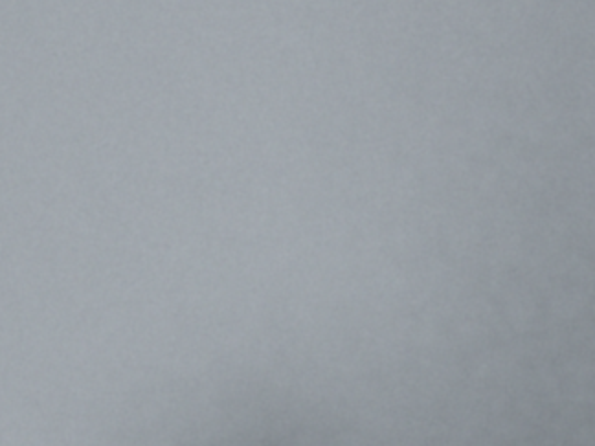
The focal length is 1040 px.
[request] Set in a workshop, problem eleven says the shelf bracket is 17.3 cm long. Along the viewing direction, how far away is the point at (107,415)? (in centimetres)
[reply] 17.2 cm
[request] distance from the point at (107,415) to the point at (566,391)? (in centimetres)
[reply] 7.3 cm
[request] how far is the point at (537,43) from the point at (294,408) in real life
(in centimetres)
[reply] 6.8 cm
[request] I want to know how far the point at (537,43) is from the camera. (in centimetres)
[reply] 15.7 cm
